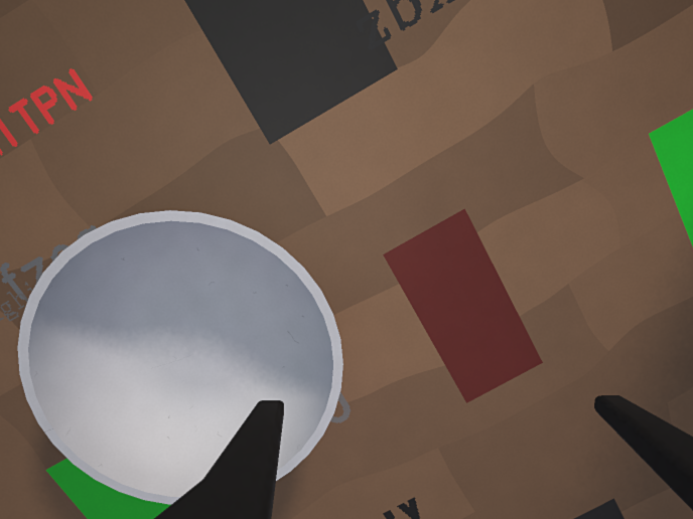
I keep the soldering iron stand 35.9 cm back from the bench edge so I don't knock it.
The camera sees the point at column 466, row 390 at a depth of 19.2 cm.
